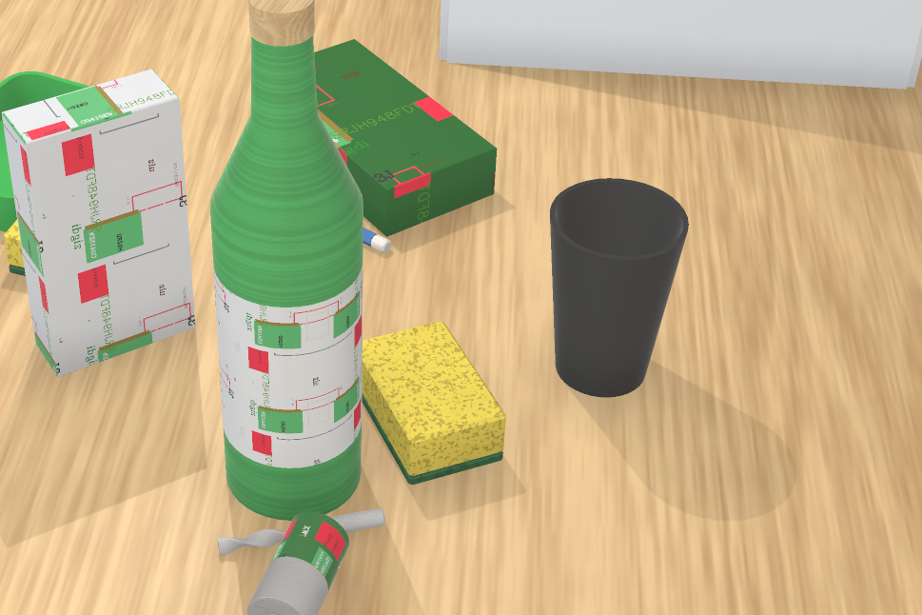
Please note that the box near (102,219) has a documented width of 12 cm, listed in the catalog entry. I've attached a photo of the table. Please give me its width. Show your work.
Real size = 12.0 cm (given)
There's nothing to calculate: the width is 12.0 cm.
